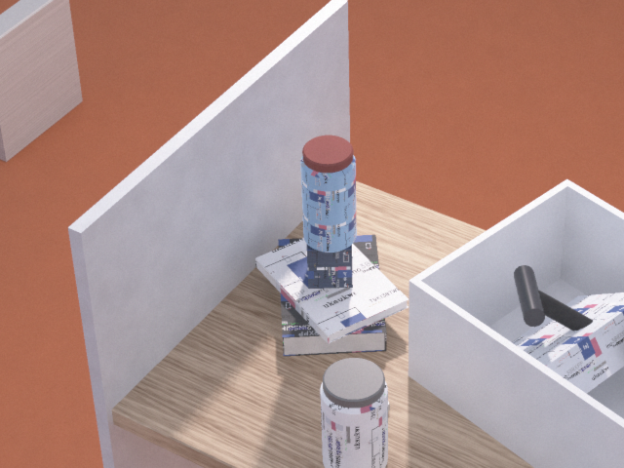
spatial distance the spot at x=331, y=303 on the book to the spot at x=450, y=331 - 0.23 m
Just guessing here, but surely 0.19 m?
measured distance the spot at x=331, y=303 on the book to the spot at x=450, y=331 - 0.23 m
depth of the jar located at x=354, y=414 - 2.18 m
